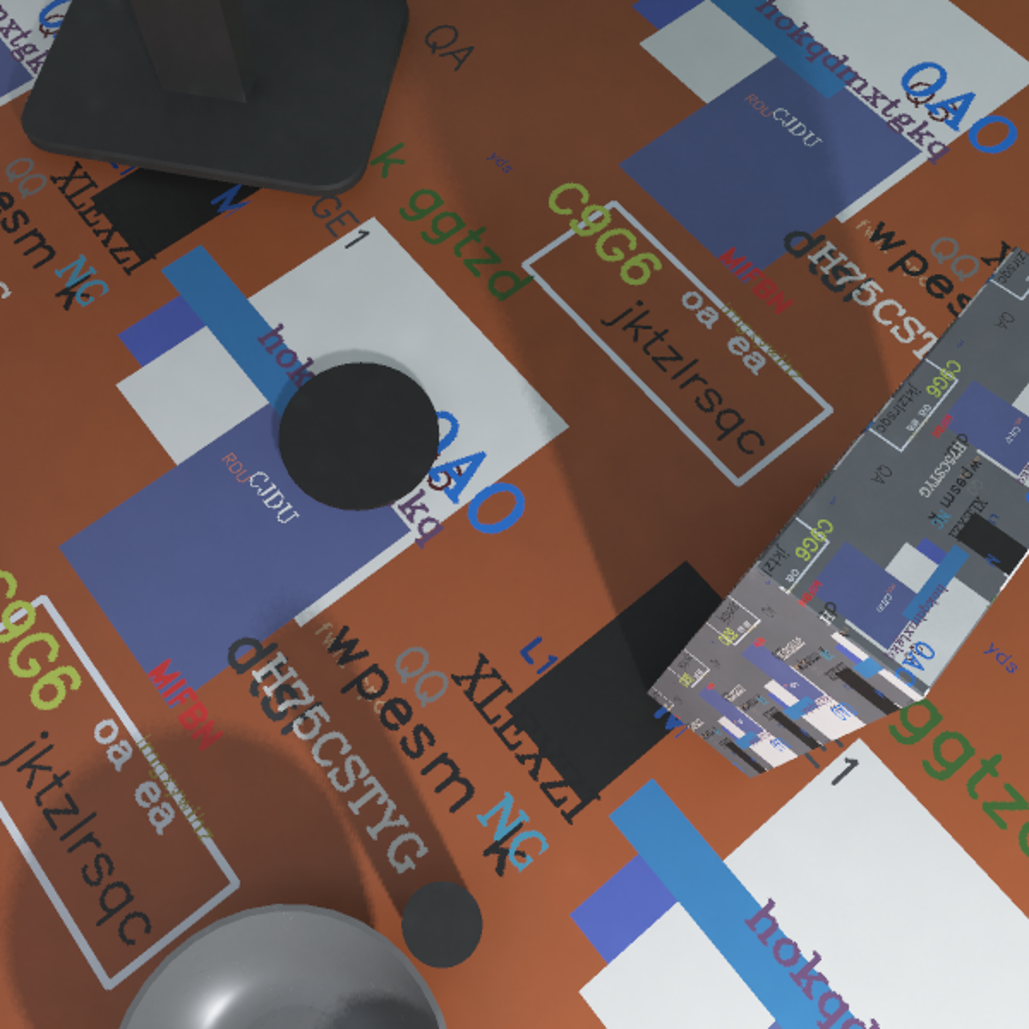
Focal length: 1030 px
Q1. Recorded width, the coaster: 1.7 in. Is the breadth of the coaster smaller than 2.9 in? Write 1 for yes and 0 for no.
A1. 1

